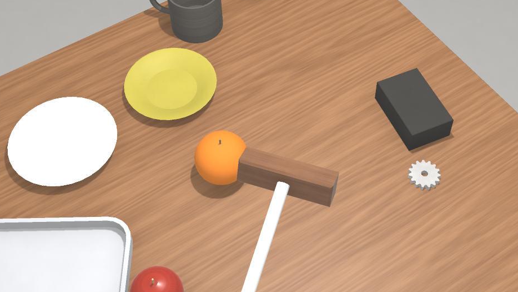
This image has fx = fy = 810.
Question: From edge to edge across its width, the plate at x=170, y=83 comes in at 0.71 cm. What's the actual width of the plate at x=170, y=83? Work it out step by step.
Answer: 0.71 cm can't be right, so I'll go by the picture.
Depth ≈ 125.9 cm
Opposite edges: (124, 83), (216, 83)
Apparent span = 216 - 124 = 92 px
Actual span = depth · apparent span / focal length = 125.9 · 92 / 810 = 14.3 cm
